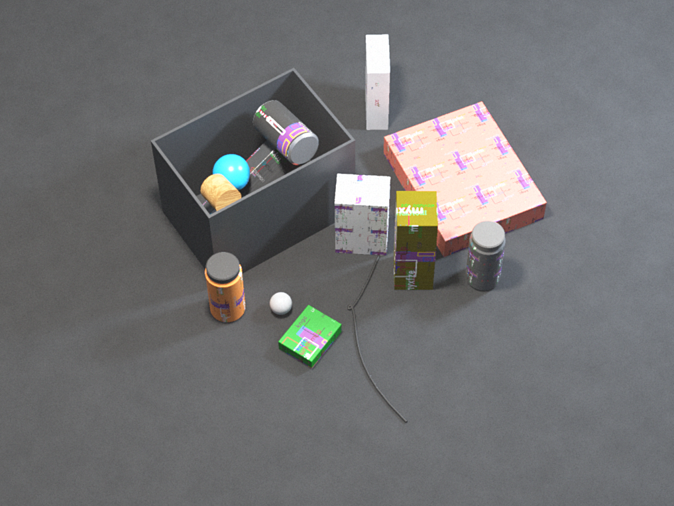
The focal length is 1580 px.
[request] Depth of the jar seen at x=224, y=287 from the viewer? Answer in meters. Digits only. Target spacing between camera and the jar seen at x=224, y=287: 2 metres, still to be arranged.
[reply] 2.72
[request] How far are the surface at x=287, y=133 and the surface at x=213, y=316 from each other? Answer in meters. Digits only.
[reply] 0.35
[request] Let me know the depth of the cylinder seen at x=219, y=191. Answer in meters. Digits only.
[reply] 2.74
